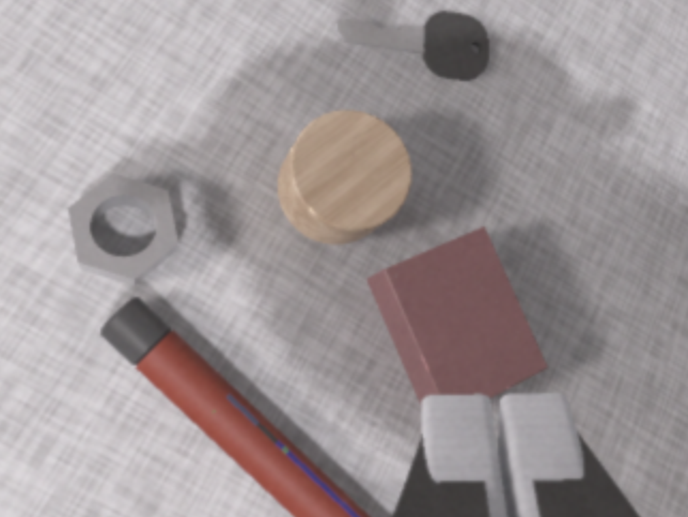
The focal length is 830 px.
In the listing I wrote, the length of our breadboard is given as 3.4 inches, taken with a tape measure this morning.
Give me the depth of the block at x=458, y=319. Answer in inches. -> Along the camera's viewing axis, the block at x=458, y=319 is 9.4 inches out.
